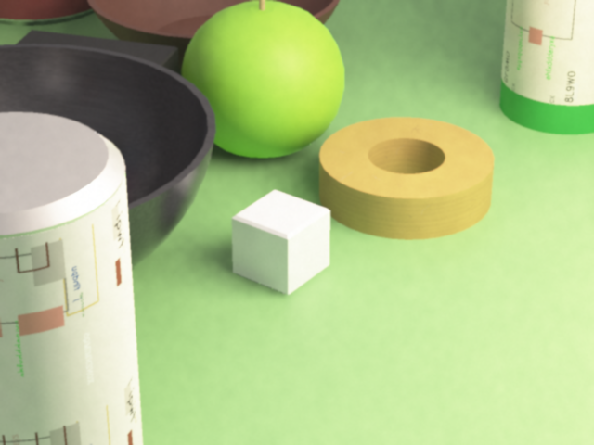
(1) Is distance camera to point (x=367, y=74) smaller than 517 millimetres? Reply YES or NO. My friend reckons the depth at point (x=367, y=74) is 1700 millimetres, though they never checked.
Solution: NO.
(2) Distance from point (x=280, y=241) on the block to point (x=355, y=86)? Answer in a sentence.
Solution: A string stretched from point (x=280, y=241) on the block to point (x=355, y=86) would measure 188 millimetres.
